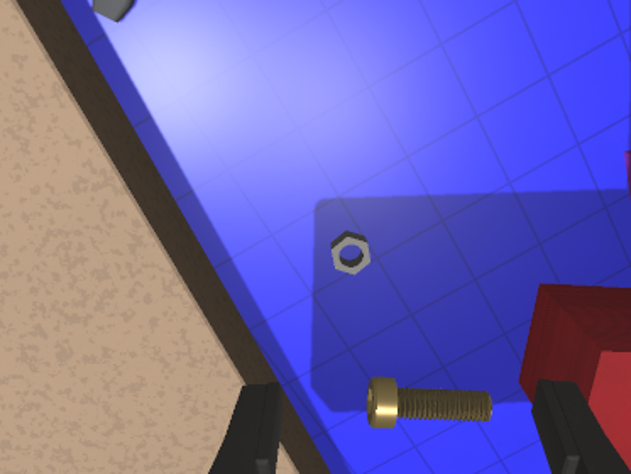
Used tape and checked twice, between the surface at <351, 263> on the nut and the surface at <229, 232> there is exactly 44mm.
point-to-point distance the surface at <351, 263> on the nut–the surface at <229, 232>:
44mm
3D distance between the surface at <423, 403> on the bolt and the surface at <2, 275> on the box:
146mm
